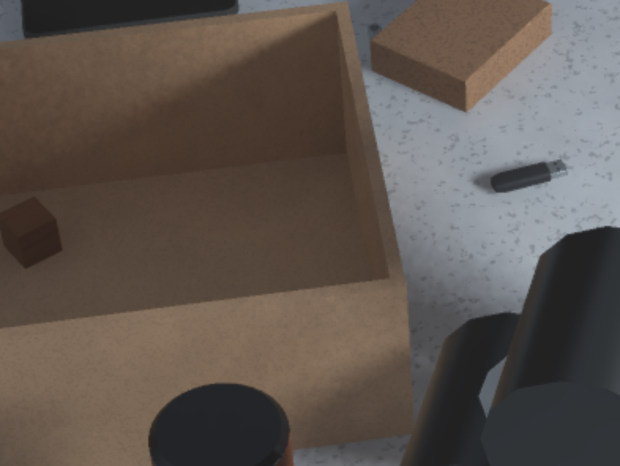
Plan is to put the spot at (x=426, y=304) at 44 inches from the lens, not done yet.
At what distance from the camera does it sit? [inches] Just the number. 54.6
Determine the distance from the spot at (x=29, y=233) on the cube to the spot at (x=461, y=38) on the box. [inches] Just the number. 12.9
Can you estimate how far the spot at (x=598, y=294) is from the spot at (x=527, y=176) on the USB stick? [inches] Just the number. 18.6
